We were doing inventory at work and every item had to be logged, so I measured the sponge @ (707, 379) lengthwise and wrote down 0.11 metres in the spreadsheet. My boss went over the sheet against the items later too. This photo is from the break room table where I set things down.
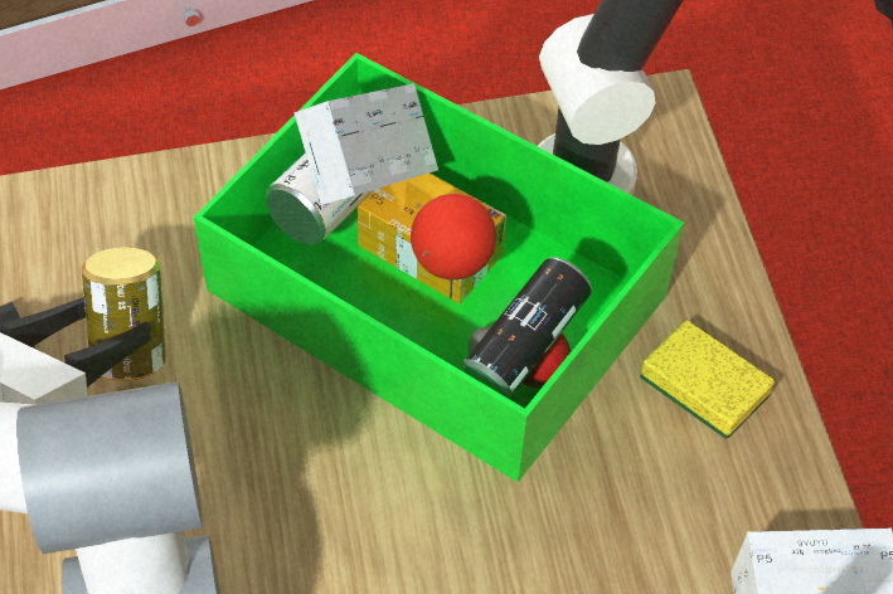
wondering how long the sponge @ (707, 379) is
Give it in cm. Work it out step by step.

Real size ≈ 11.0 cm (given)
No estimate is needed, so the answer is 11.0 cm.
